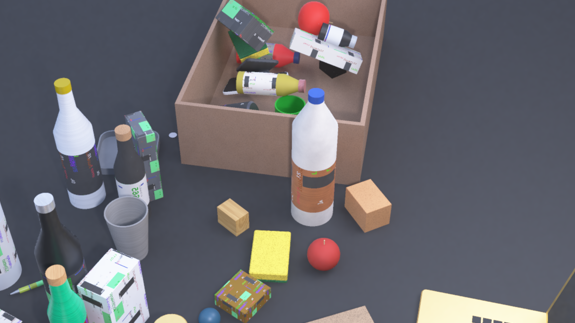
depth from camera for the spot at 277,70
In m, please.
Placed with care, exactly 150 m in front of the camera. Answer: That 150 m doesn't fit this picture. I'd estimate 2.04 m.
